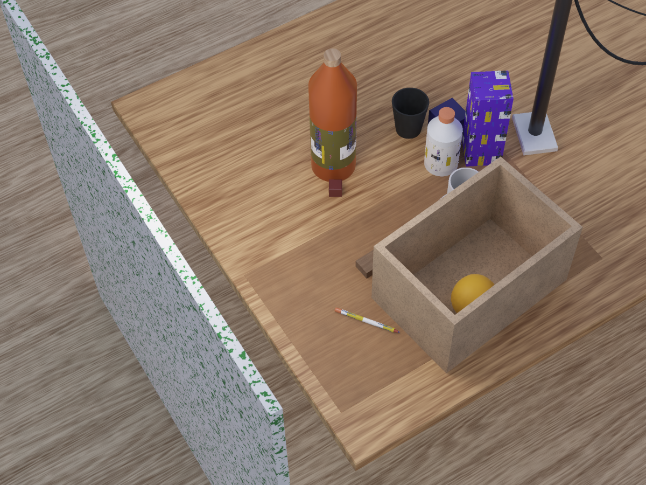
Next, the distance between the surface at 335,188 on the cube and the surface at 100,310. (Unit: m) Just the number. 0.91
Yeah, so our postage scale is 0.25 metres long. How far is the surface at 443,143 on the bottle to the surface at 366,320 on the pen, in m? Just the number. 0.37
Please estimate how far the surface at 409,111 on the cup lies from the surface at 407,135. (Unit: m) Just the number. 0.05
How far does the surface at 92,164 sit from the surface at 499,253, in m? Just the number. 0.76
